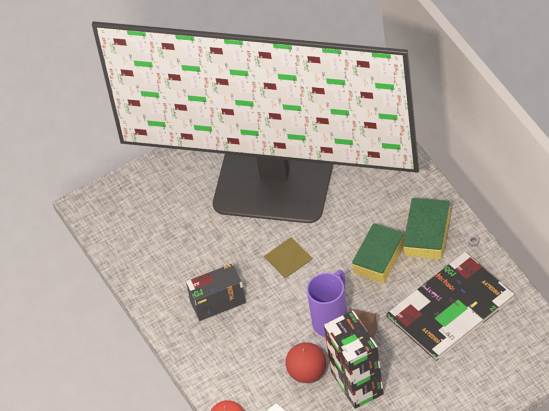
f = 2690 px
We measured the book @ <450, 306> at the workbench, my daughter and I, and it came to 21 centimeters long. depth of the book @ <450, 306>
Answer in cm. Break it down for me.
Real span = 21.0 cm (as stated)
Opposite edges: (410, 337), (490, 273)
Apparent span = sqrt((490 - 410)**2 + (337 - 273)**2) = 102 px
Distance from the camera = focal length * real span / apparent span = 2690 * 21.0 / 102 = 553.8 cm
